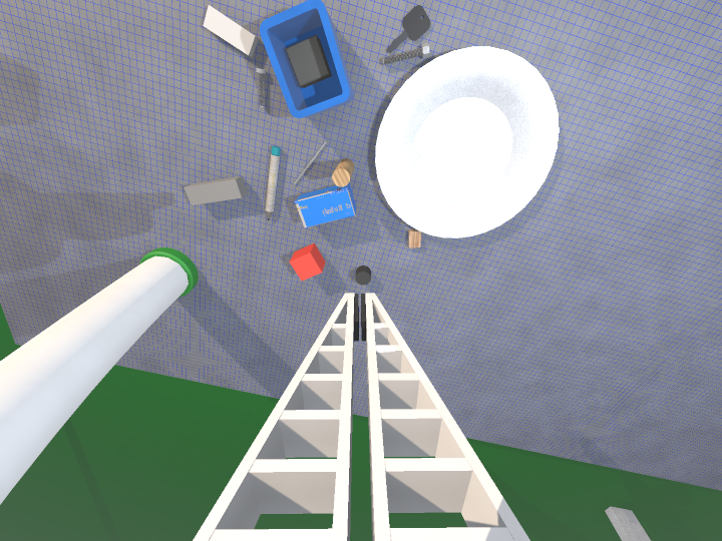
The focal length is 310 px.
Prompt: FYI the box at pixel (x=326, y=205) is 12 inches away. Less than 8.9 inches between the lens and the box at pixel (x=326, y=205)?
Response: no

